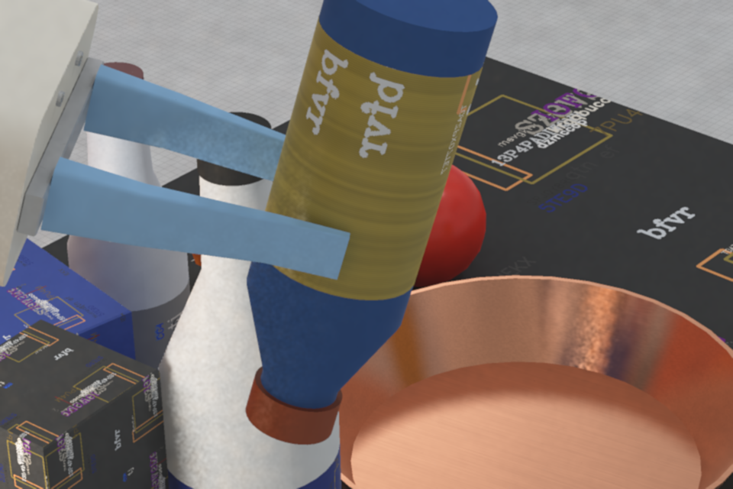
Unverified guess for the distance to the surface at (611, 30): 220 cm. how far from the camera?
303.9 cm.
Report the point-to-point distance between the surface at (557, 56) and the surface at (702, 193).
157.8 cm.
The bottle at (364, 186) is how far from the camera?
65.8 cm.
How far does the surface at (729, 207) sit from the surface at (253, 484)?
58.9 cm.
